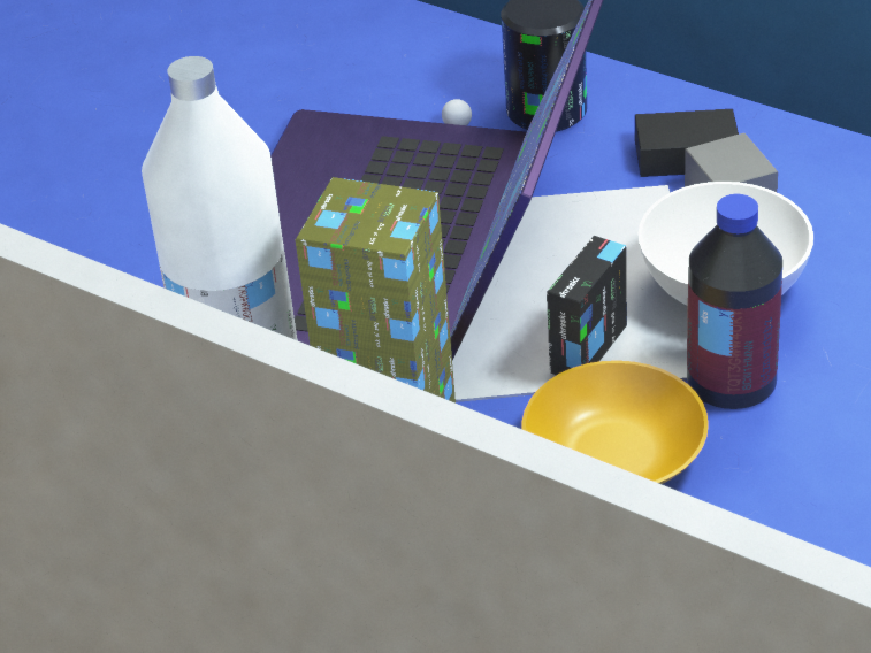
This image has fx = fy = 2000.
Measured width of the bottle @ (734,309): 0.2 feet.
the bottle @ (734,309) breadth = 0.2 feet
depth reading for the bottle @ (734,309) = 4.3 feet
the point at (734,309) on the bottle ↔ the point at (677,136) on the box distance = 1 foot
